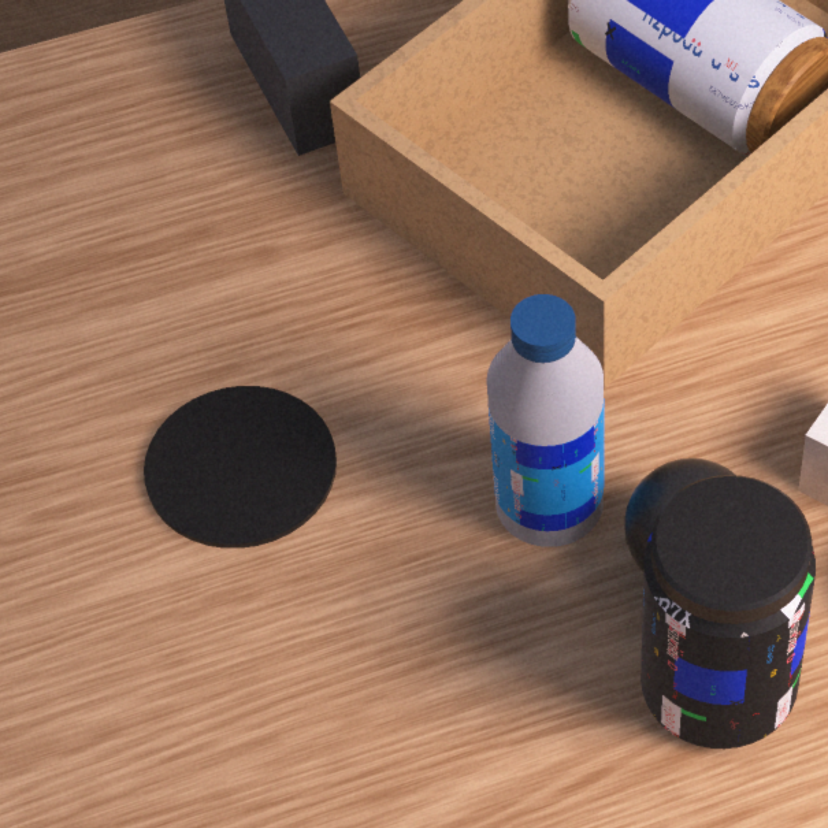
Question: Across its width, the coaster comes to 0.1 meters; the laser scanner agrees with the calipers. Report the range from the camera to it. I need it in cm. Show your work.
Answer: True size = 10.0 cm, as given
Edges: (144, 467), (335, 467)
Size in the image = 335 - 144 = 191 px
Focal length ≈ 2290 px
Distance = focal length · true size / size in the image = 2290 · 10.0 / 191 = 119.9 cm
